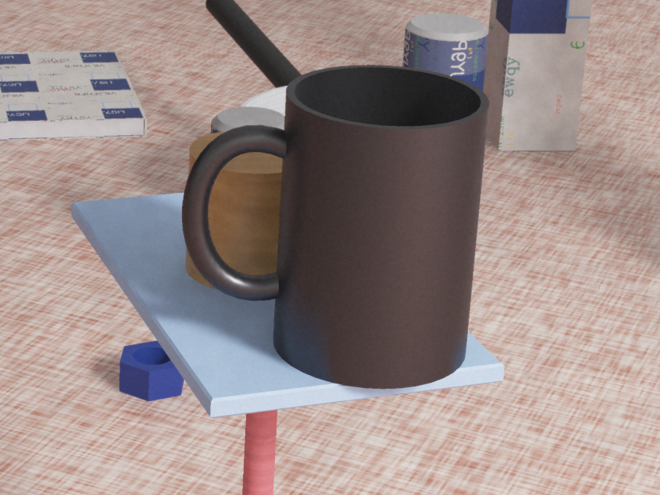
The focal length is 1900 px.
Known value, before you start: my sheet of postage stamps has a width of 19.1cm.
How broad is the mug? roughly 10.8cm
